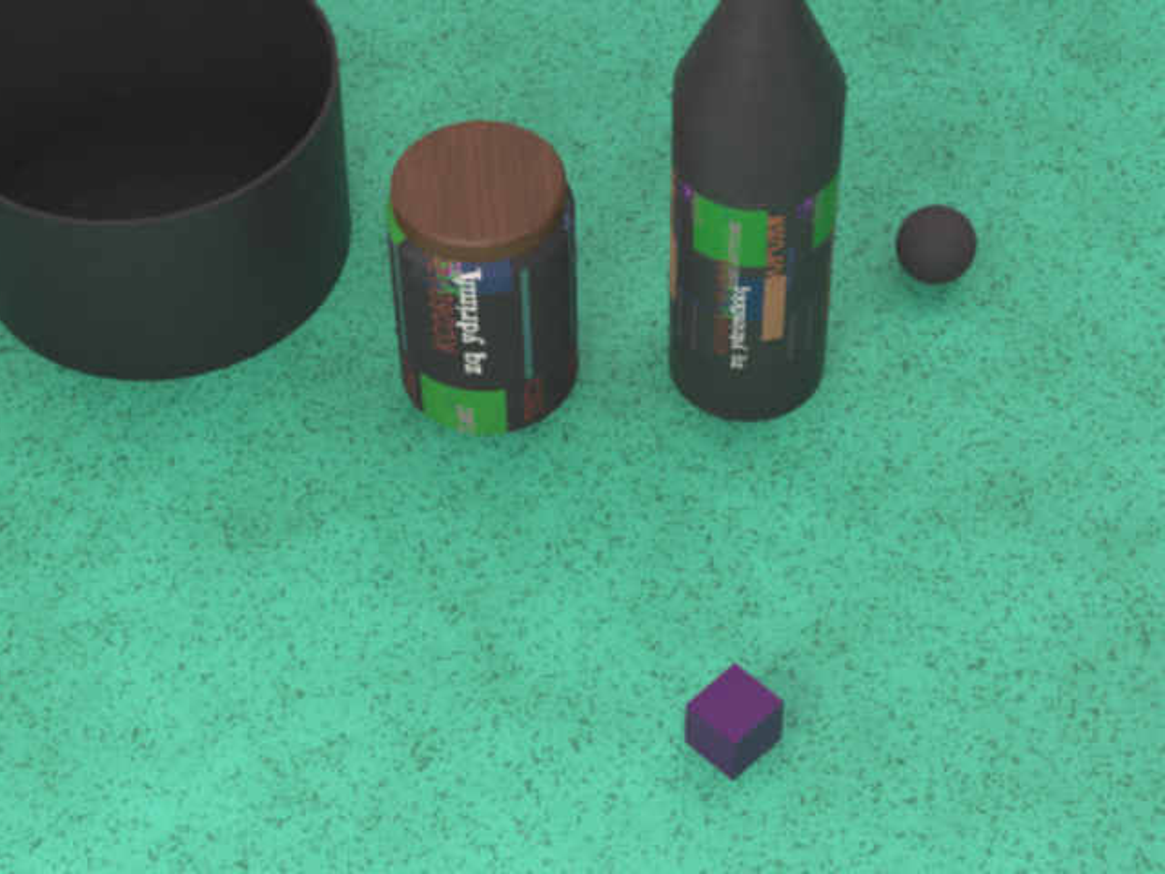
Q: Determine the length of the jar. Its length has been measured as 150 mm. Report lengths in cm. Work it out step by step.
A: Actual size ≈ 15.0 cm (given)
So the length is 15.0 cm.
